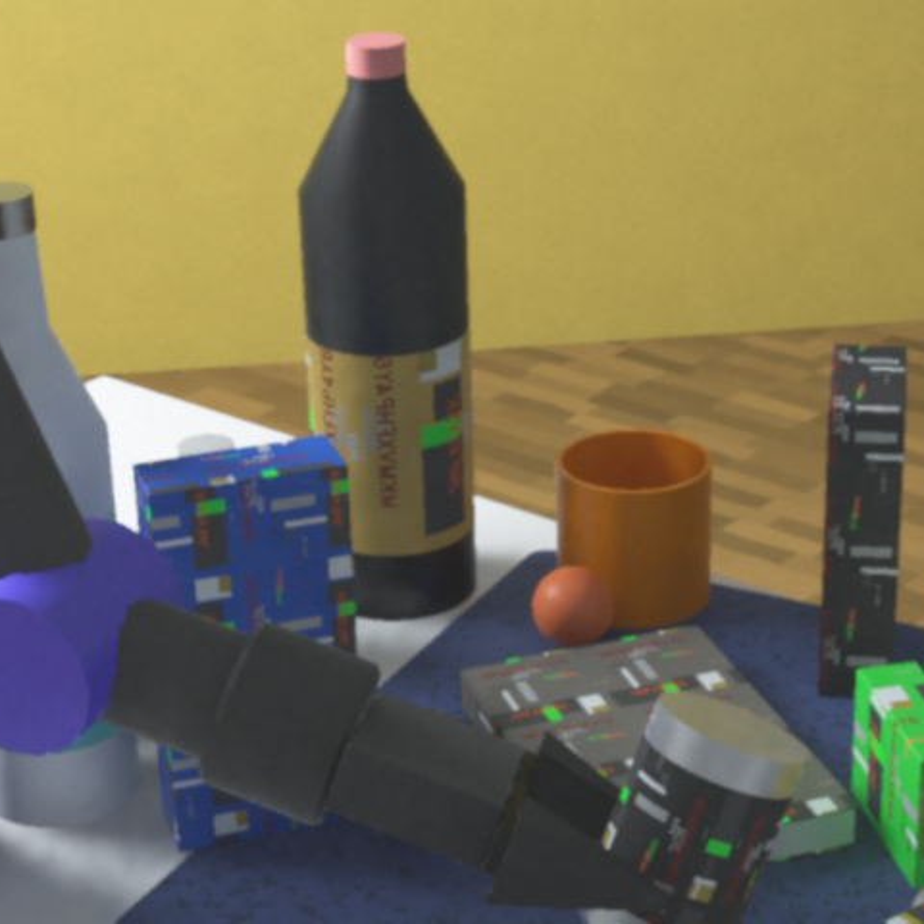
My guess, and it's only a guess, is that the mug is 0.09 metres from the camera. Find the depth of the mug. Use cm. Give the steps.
True span ≈ 8.2 cm
Endpoints: (557, 528), (709, 528)
Apparent span = 709 − 557 = 152 px
Focal length ≈ 2510 px
Distance = focal length × true span / apparent span = 2510 × 8.2 / 152 = 135.4 cm
